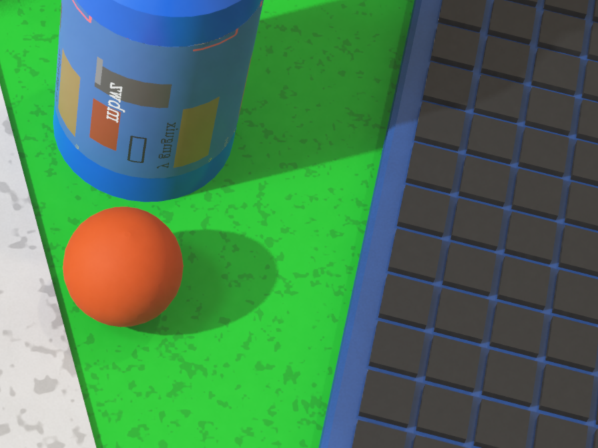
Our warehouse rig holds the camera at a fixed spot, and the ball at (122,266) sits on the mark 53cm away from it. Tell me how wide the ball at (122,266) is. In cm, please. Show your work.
Depth ≈ 53.0 cm (your figure)
Endpoints: (63, 266), (182, 266)
Size in the image = 182 - 63 = 119 px
Focal length ≈ 1820 px
Real size = depth · size in the image / focal length = 53.0 · 119 / 1820 = 3.5 cm
